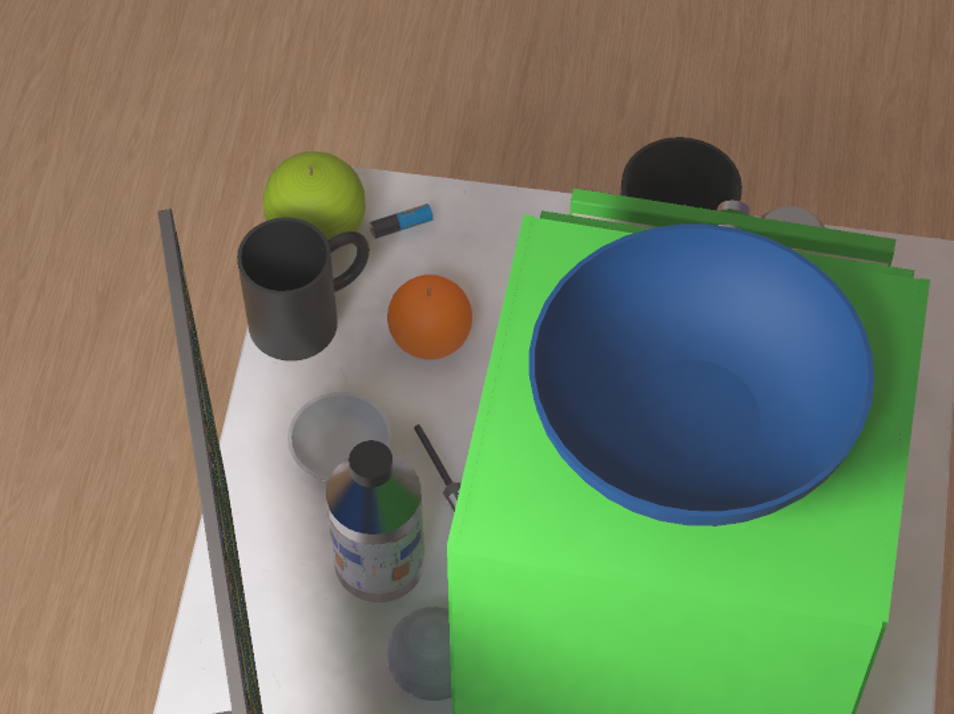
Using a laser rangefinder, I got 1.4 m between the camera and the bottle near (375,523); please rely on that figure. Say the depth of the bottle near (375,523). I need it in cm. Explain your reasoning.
Distance from the camera ≈ 140.0 cm (from the question)
Answer: 140.0 cm
